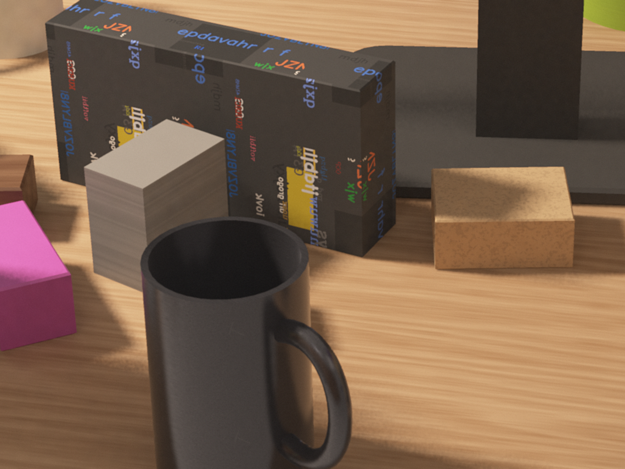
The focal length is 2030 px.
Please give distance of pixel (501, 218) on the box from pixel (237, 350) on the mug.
About 227 mm
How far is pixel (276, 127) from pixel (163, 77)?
About 67 mm
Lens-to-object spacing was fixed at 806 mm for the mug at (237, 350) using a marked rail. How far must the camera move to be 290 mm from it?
516 mm
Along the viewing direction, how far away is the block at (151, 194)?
About 966 mm
